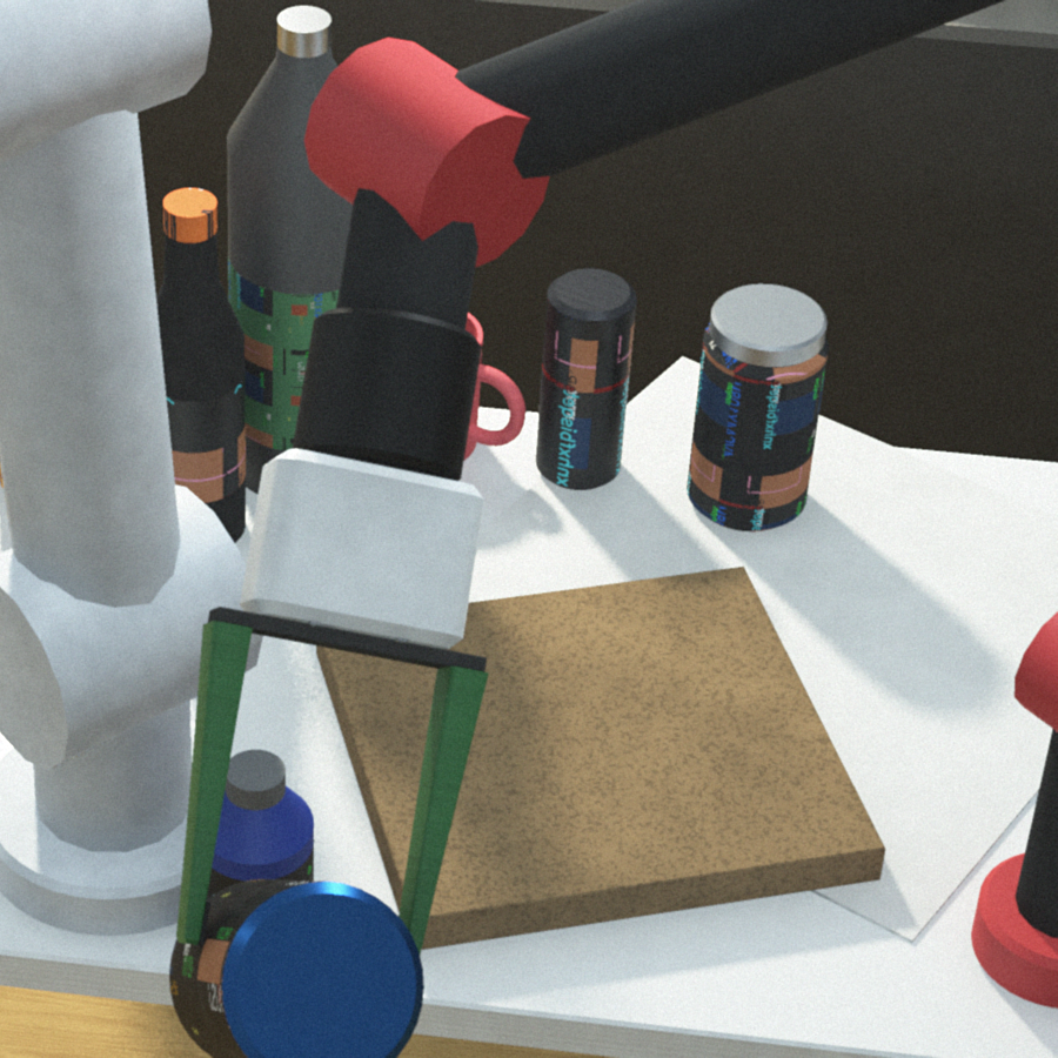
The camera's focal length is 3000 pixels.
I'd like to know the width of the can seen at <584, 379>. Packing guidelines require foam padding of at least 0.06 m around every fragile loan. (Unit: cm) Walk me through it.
Distance from the camera: about 180.3 cm
Edges: (540, 376), (628, 382)
Size in the image = sqrt((628 - 540)^2 + (382 - 376)^2) = 88 px
Actual size = distance from the camera * size in the image / focal length = 180.3 * 88 / 3000 = 5.3 cm
